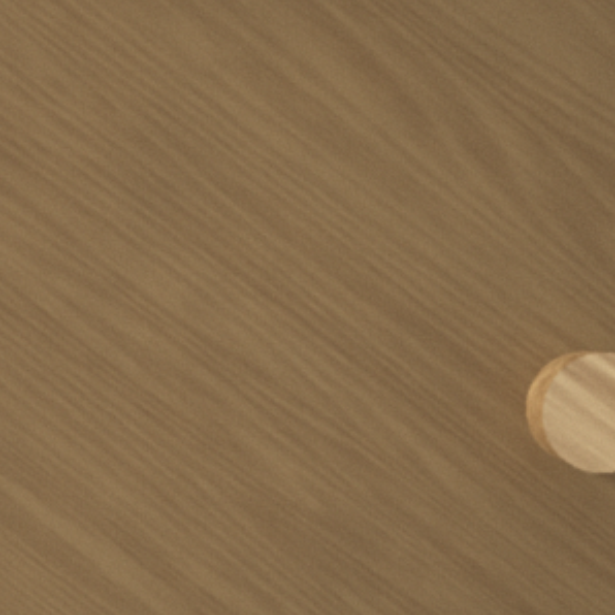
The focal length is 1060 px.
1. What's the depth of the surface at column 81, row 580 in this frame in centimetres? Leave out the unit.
32.8
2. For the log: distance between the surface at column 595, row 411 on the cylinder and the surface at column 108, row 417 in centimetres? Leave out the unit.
14.7
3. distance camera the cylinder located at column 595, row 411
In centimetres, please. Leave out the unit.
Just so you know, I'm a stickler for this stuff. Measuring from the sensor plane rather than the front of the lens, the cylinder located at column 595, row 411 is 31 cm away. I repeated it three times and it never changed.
31
